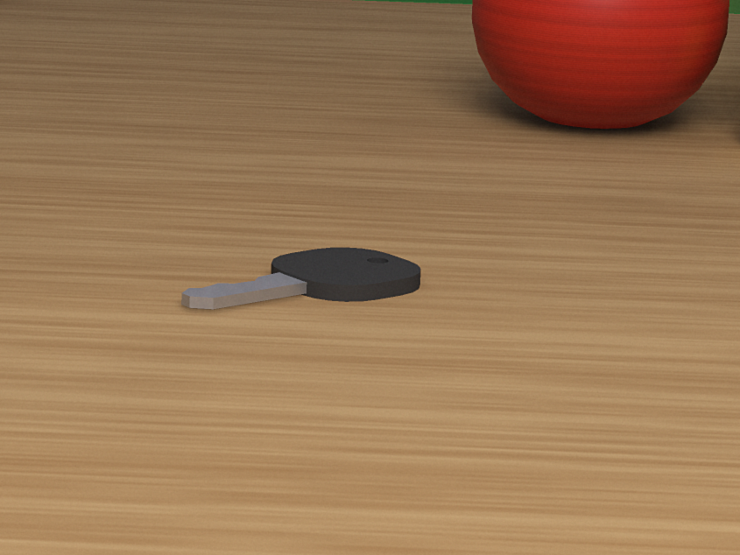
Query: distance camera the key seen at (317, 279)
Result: 0.48 meters.
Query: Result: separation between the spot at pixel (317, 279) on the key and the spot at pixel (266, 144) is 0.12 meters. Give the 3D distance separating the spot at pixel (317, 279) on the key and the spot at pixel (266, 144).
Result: 0.12 meters.
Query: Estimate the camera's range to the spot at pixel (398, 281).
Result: 0.45 meters.
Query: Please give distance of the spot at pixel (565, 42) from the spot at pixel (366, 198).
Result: 0.07 meters.
